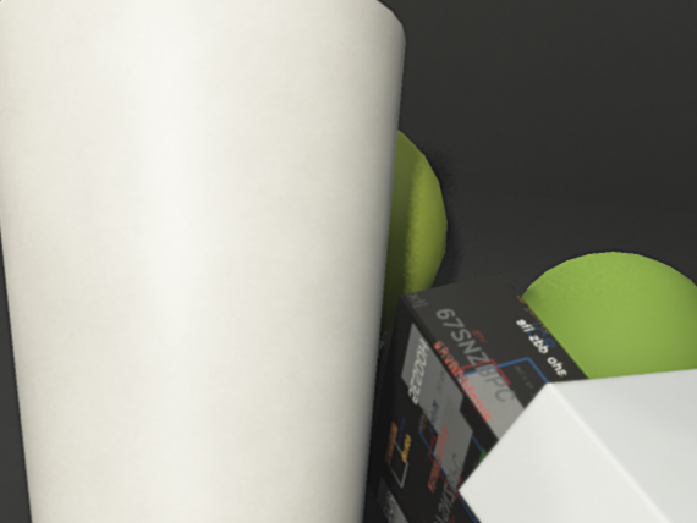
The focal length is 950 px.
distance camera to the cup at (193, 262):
6.3in
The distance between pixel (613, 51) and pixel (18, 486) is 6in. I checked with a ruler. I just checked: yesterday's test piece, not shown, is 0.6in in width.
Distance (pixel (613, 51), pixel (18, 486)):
6in
